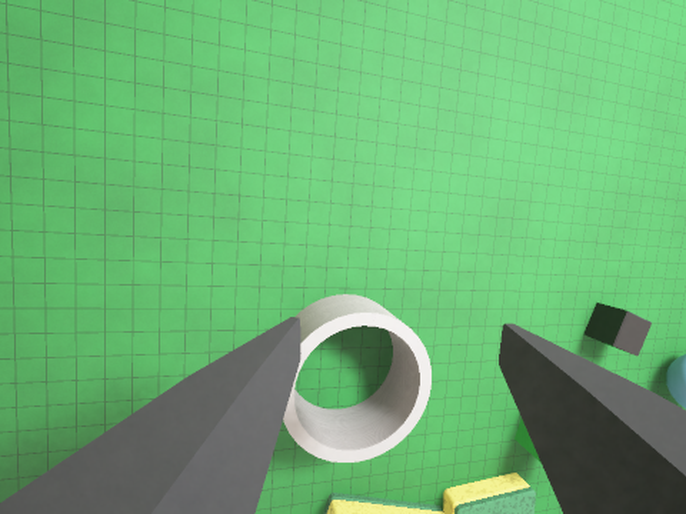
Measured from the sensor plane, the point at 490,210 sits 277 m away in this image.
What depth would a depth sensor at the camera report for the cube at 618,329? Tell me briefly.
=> It's 284 mm away.
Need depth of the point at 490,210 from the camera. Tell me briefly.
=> 277 m can't be right. It looks like about 277 mm.
